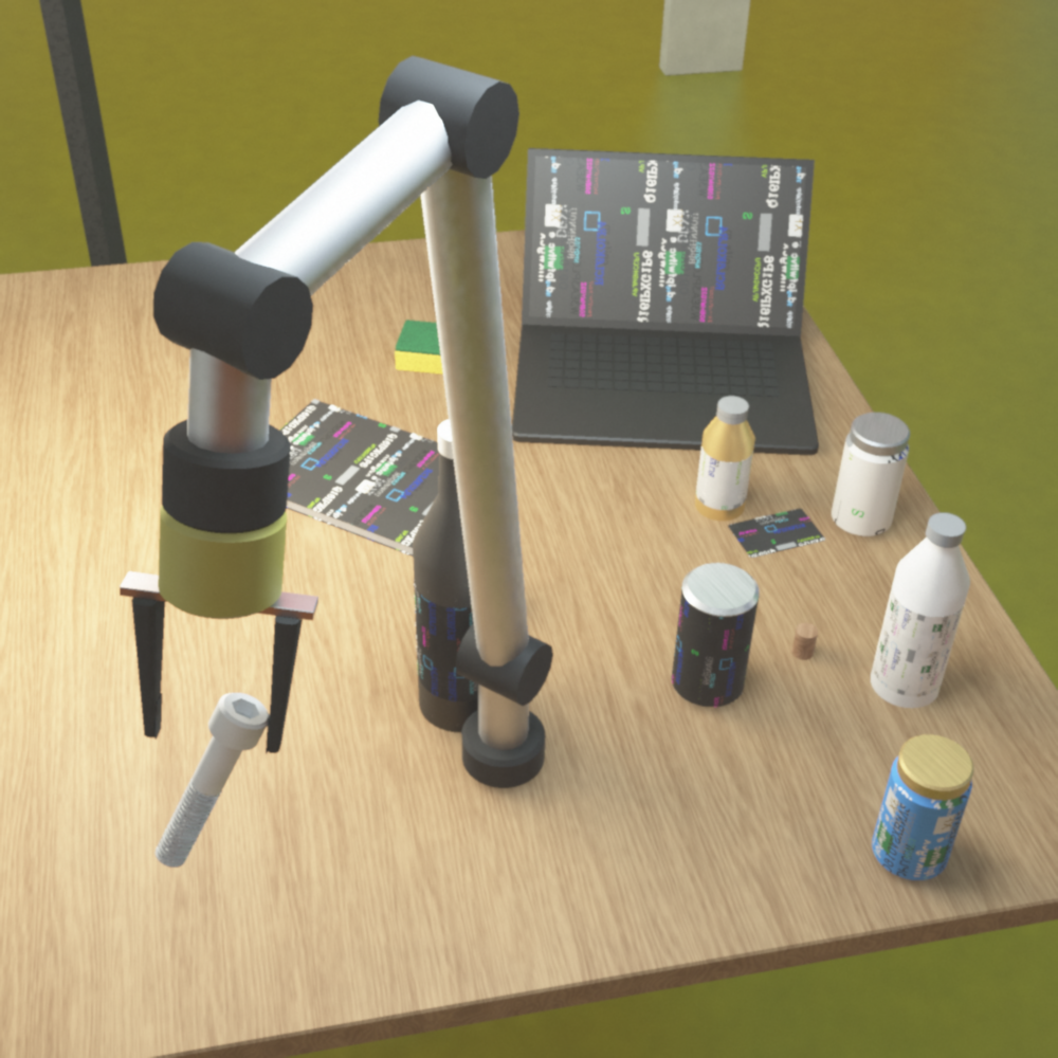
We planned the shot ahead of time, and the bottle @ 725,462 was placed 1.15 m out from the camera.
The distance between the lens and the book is 1.21 m.
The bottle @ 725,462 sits 1.15 m from the camera.
